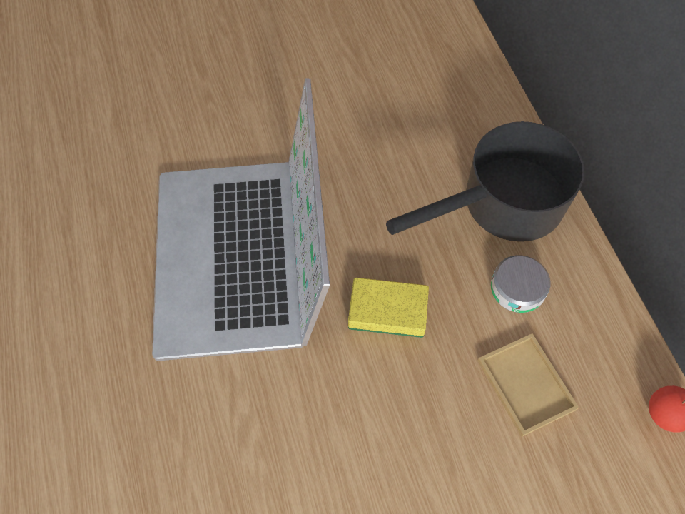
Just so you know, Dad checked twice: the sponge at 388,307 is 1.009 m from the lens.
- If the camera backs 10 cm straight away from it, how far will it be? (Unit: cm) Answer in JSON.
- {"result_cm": 110.9}
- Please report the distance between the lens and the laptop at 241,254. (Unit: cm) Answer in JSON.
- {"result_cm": 107.3}
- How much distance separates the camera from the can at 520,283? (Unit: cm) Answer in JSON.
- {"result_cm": 102}
